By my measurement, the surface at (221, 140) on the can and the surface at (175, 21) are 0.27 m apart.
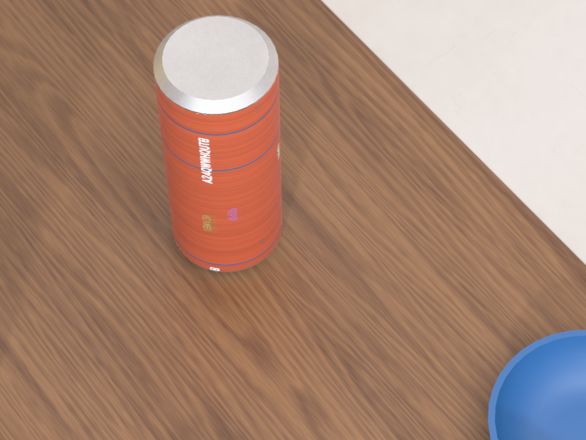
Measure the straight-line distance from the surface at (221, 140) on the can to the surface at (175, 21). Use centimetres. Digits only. 27
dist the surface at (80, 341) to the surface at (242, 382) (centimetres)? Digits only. 10.9
